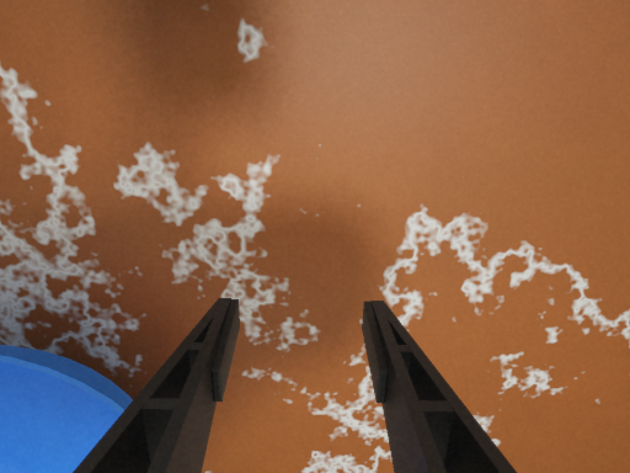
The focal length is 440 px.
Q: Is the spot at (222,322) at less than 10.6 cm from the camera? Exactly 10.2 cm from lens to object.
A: yes
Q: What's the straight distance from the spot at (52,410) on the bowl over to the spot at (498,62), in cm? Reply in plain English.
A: It comes to 24.1 cm.
